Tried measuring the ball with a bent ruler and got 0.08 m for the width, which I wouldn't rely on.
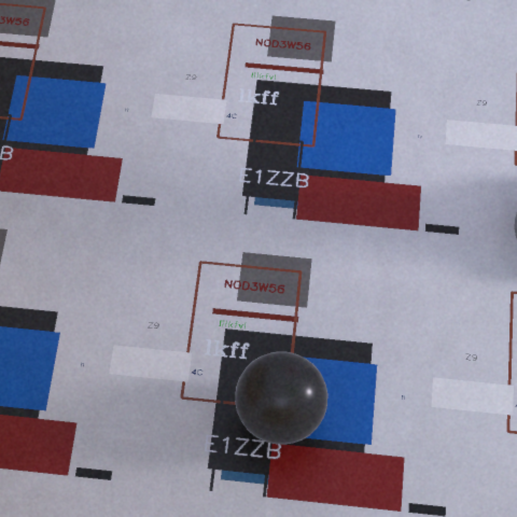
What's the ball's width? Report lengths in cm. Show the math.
Depth ≈ 125.3 cm
Edge pixels: (235, 397), (326, 397)
Size in the image = 326 - 235 = 91 px
Focal length ≈ 1760 px
Physical size = depth · size in the image / focal length = 125.3 · 91 / 1760 = 6.5 cm
